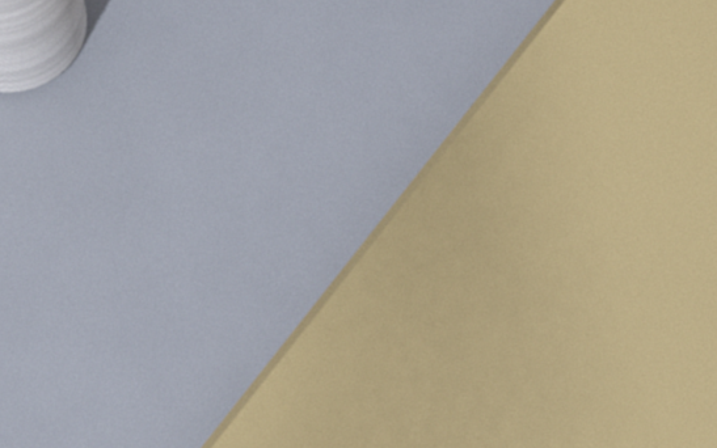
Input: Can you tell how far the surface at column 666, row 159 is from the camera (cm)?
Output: 54 cm.
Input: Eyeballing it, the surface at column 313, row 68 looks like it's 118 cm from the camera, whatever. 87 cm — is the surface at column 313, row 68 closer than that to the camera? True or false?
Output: True.
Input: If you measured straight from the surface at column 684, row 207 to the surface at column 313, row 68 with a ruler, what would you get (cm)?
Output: 7 cm.
